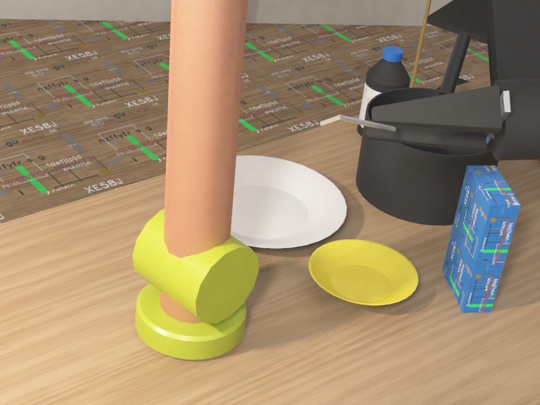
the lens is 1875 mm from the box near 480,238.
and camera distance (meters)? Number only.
1.875
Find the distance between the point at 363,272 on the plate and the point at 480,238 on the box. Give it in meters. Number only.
0.236
